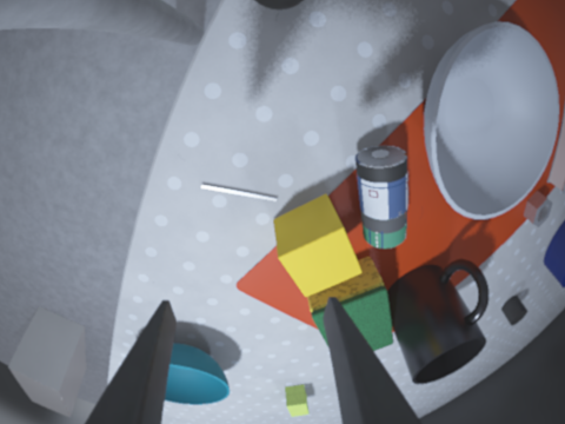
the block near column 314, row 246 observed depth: 160 millimetres
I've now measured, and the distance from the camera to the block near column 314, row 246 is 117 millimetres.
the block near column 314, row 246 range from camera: 117 millimetres
